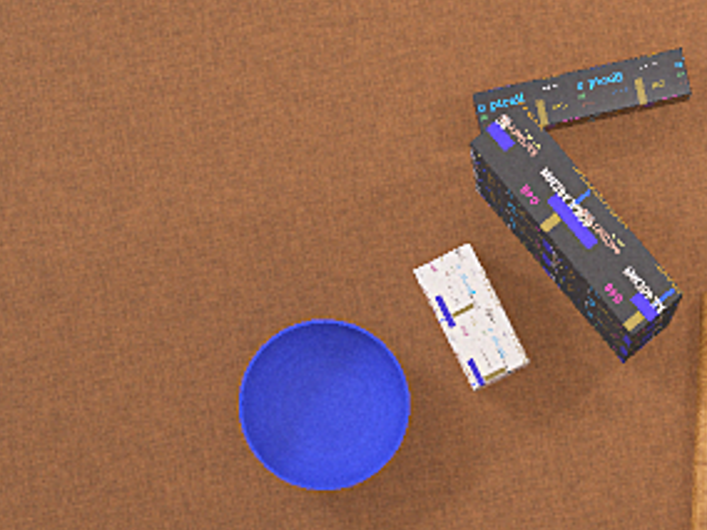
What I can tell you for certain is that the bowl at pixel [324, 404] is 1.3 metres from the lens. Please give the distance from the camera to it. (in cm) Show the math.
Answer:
Depth ≈ 130.0 cm (from the question)
No estimate is needed, so the answer is 130.0 cm.
